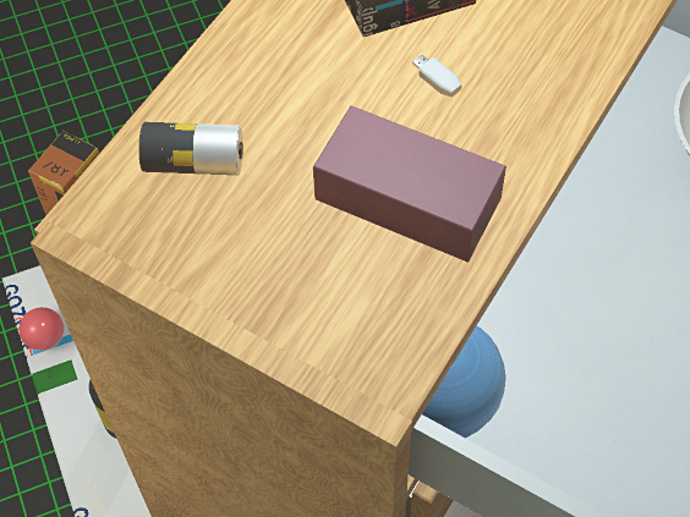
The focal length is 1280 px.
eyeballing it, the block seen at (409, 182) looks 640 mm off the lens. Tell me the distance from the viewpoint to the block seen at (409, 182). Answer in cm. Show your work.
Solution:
Actual size ≈ 8.9 cm
Edges: (326, 148), (491, 216)
Size in pixels = sqrt((491 - 326)^2 + (216 - 148)^2) = 178 px
Distance = focal length * actual size / size in pixels = 1280 * 8.9 / 178 = 64.0 cm
